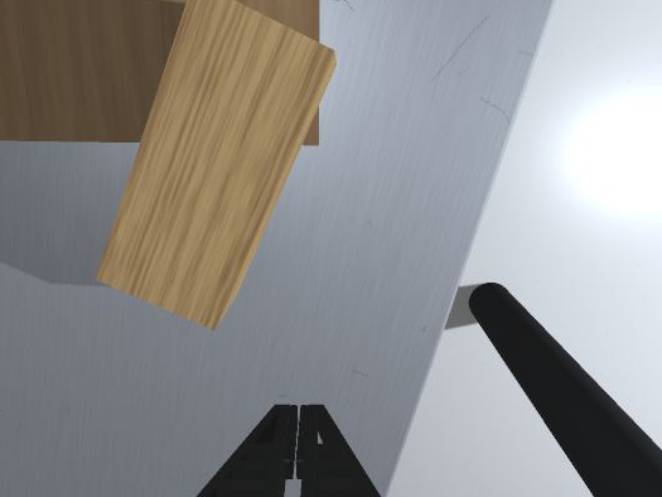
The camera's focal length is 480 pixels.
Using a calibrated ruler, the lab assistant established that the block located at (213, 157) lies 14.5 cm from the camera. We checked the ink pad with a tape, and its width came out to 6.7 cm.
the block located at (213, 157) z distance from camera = 14.5 cm
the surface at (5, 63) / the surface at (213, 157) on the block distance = 9.5 cm
